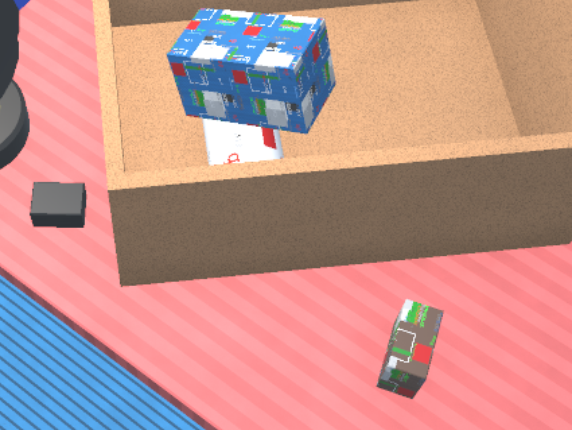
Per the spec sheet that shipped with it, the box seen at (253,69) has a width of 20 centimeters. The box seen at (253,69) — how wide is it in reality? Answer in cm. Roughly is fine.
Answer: 20 centimeters
